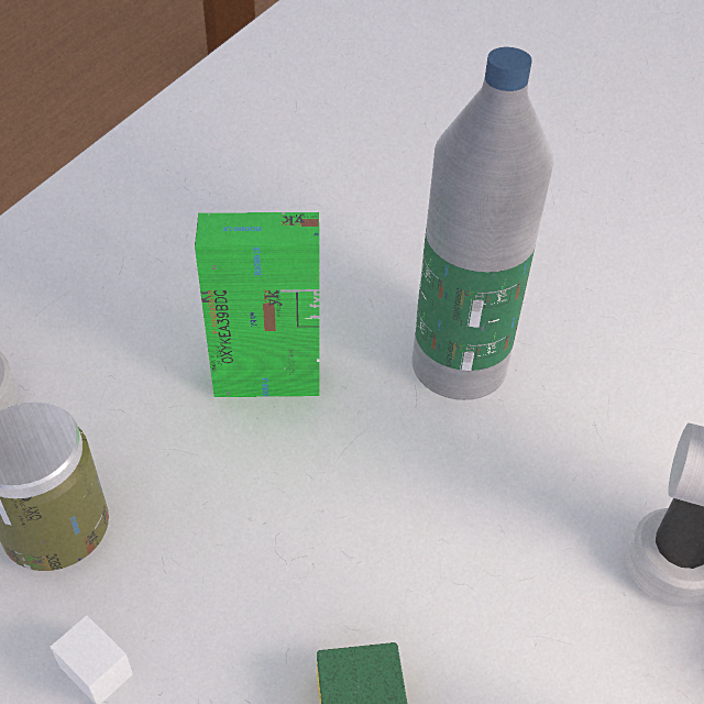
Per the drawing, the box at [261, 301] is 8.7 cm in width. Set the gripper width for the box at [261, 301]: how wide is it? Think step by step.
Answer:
True span ~ 8.7 cm (from the question)
There's nothing to calculate: the width is 8.7 cm.
